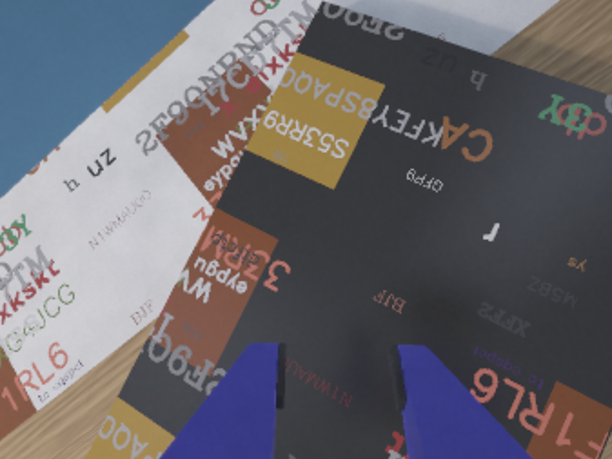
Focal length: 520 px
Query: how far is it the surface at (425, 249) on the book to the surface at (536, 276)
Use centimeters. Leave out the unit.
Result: 3.9
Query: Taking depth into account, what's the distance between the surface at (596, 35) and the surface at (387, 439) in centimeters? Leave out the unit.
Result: 17.2
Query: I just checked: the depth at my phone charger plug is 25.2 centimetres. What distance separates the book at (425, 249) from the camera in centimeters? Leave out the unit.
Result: 19.6
